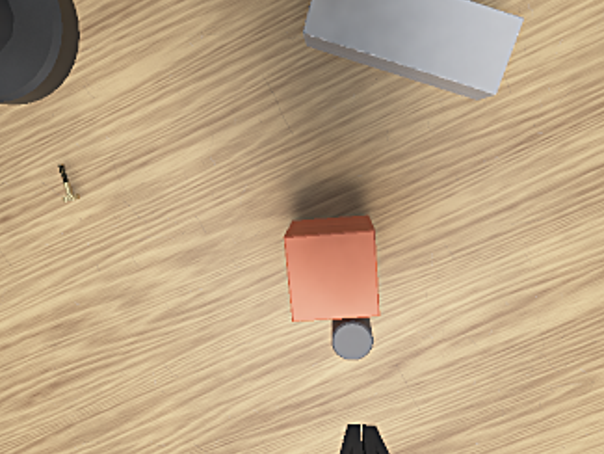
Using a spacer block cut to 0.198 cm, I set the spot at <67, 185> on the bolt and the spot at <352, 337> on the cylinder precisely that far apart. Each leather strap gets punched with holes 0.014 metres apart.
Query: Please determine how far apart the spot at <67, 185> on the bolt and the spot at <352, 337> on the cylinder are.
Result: That 0.198 cm doesn't fit this picture. I'd estimate 0.198 metres.
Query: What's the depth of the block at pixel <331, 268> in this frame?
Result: 0.235 metres
